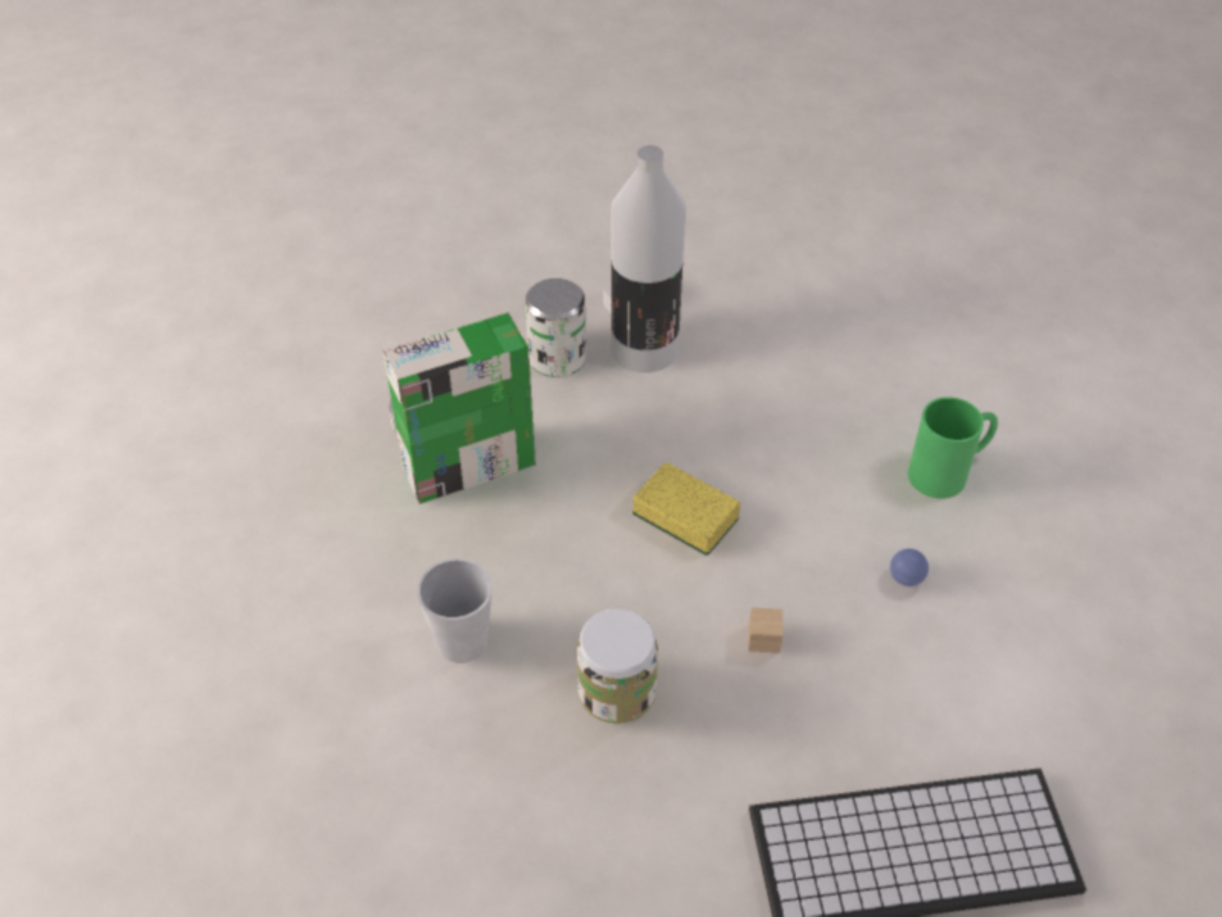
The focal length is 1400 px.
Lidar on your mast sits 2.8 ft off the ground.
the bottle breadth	0.3 ft
